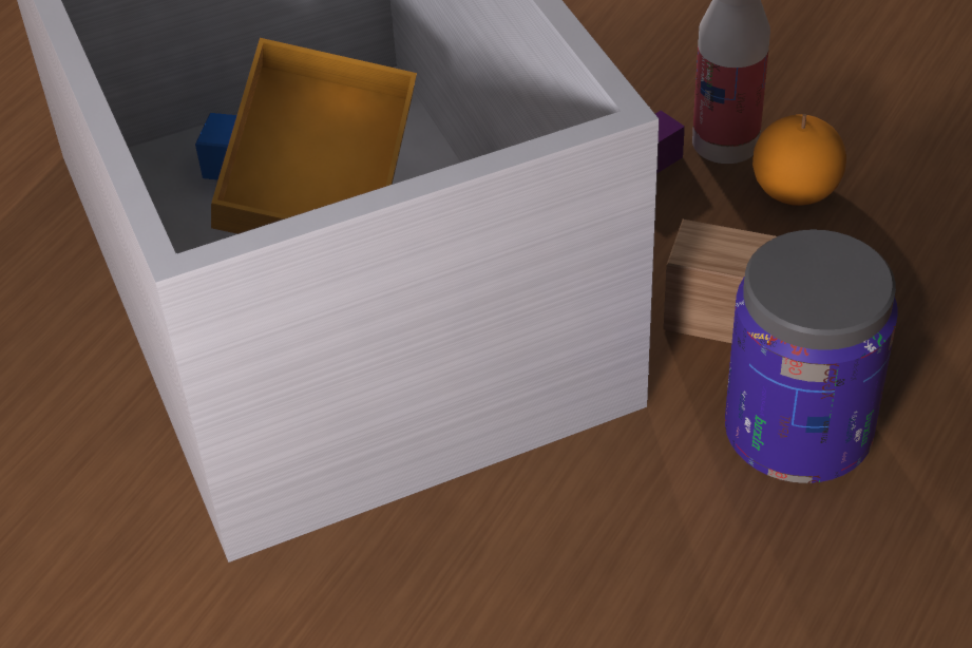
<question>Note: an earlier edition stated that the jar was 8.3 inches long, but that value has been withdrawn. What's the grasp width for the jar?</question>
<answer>Just about 3.2 inches.</answer>
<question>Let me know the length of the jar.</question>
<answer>5.6 inches end to end.</answer>
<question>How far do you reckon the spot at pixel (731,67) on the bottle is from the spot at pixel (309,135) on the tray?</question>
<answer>That's roughly 10.9 inches.</answer>
